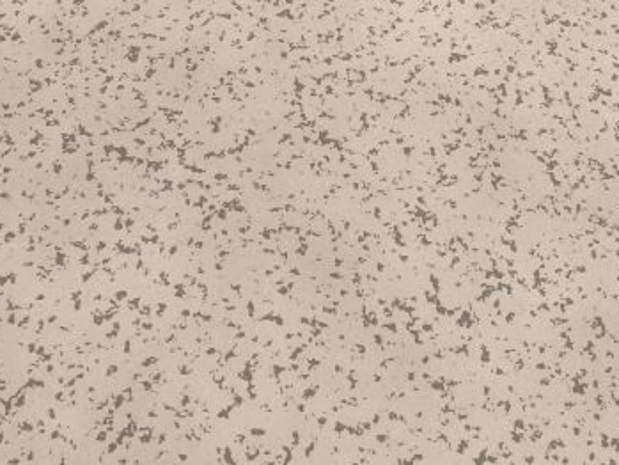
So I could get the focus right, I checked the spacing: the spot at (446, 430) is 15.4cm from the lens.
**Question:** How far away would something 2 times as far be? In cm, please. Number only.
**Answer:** 30.8

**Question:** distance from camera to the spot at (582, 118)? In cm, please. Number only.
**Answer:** 18.6

